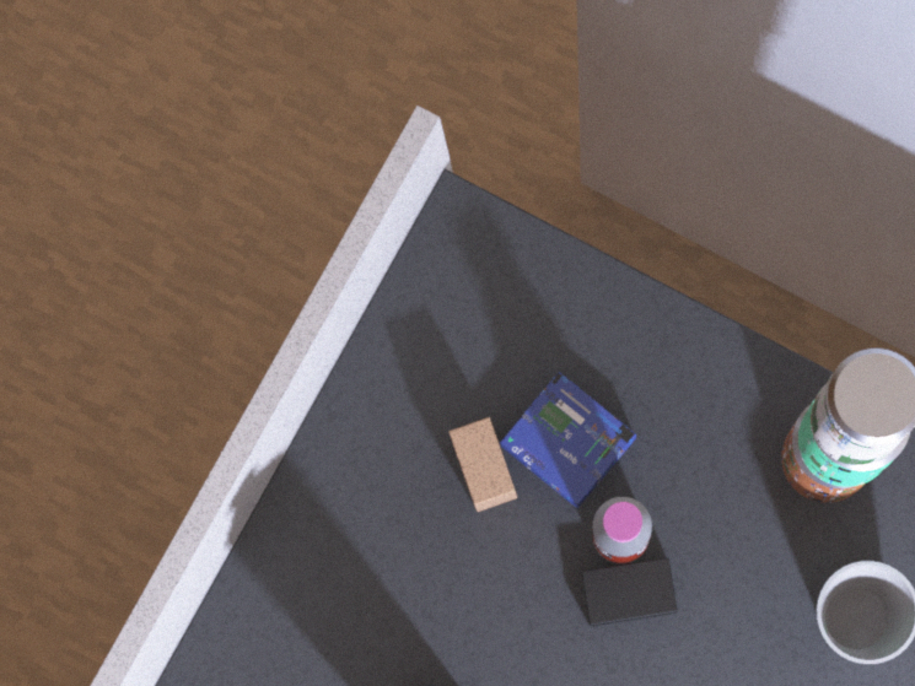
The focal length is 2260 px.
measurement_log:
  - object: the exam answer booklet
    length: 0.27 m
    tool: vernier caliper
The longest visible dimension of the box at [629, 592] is 0.07 m.
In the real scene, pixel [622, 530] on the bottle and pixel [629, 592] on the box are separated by 0.11 m, point to point.
